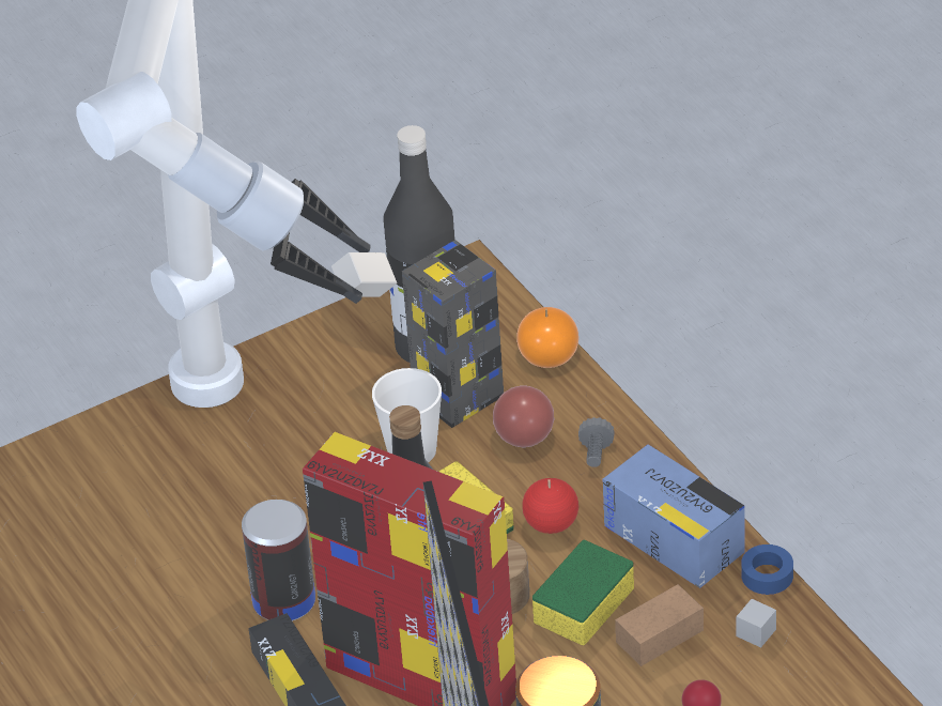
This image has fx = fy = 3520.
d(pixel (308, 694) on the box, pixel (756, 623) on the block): 1.5 ft
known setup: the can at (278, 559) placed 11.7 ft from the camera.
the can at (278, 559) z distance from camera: 11.7 ft
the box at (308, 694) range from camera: 11.5 ft
